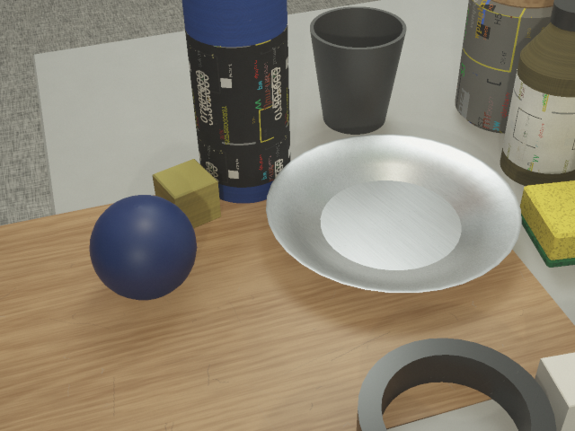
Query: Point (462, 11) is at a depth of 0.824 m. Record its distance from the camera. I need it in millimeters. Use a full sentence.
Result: In camera coordinates, point (462, 11) has a depth of 824 millimetres.
